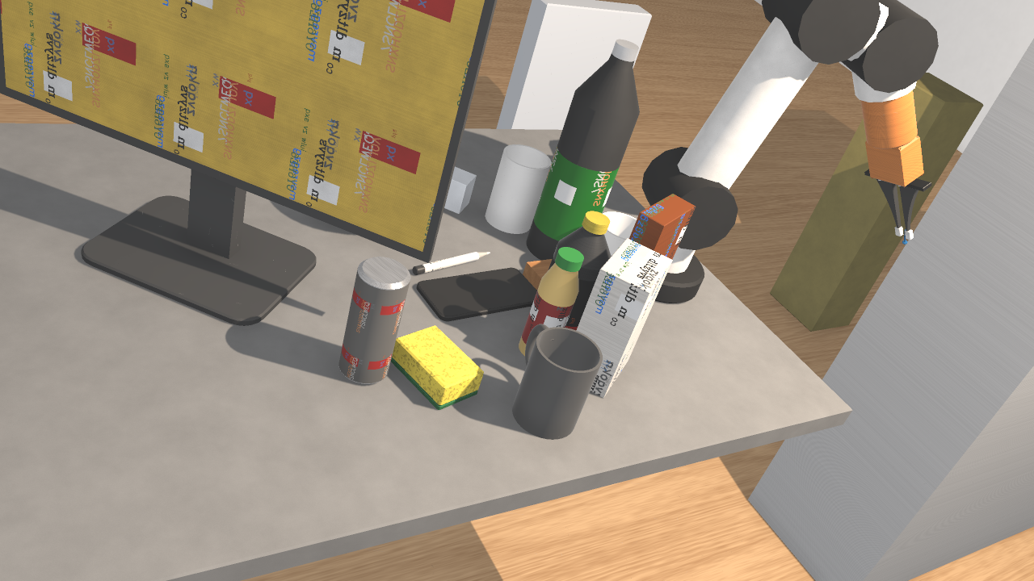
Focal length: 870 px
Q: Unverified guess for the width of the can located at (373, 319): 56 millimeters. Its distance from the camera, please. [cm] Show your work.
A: Actual size ≈ 5.2 cm
Edges: (348, 315), (399, 325)
Size in the image = √((399 - 348)² + (325 - 315)²) = 52 px
Distance = focal length × actual size / size in the image = 870 × 5.2 / 52 = 87.0 cm
